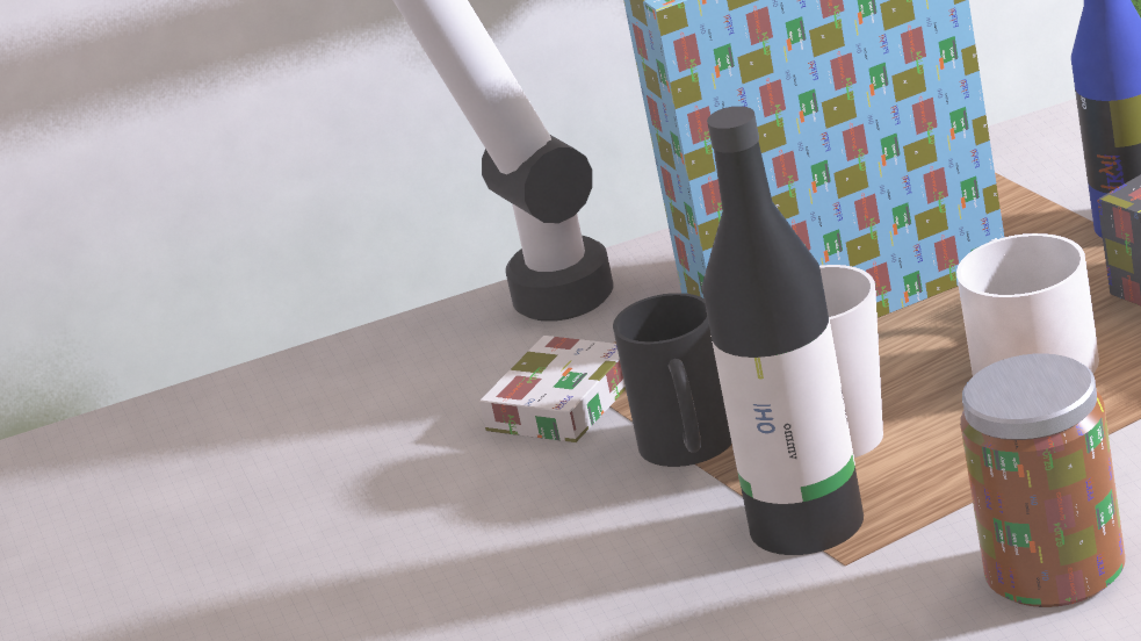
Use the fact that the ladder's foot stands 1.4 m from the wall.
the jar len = 0.16 m.
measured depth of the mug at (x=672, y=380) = 2.61 m.
